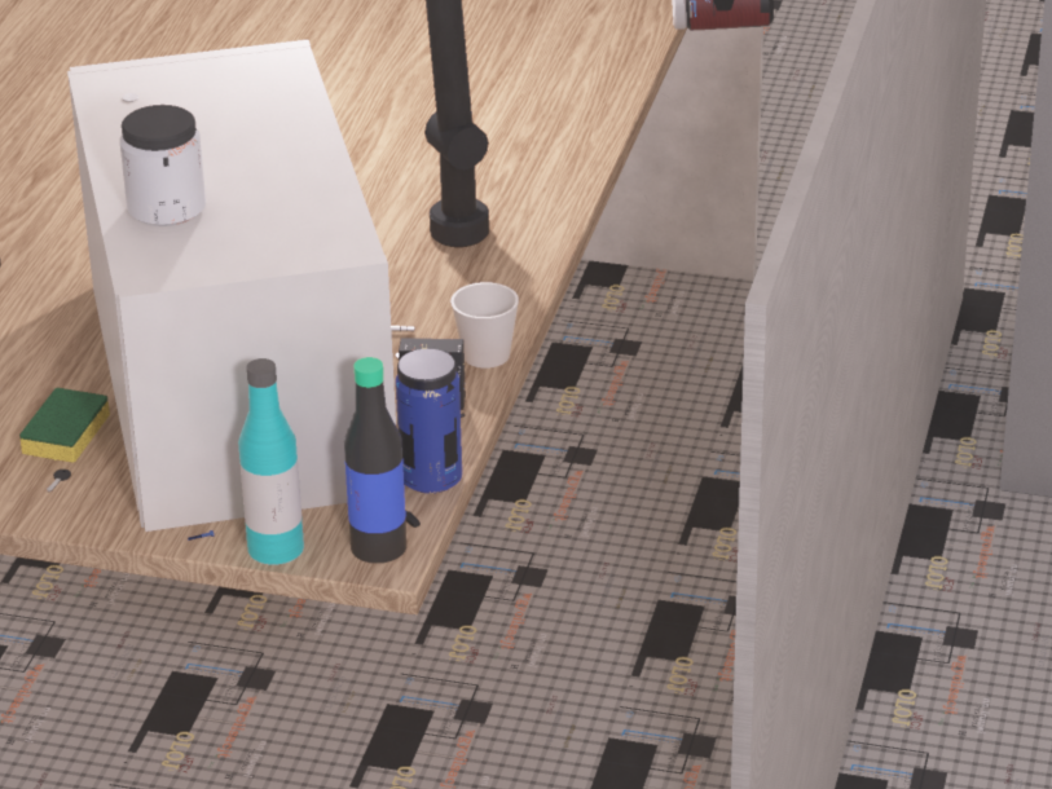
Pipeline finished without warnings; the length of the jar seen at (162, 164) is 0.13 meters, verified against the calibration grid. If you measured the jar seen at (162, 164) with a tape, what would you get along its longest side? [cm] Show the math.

Physical size ≈ 13.0 cm (your figure)
There's nothing to calculate: the length is 13.0 cm.
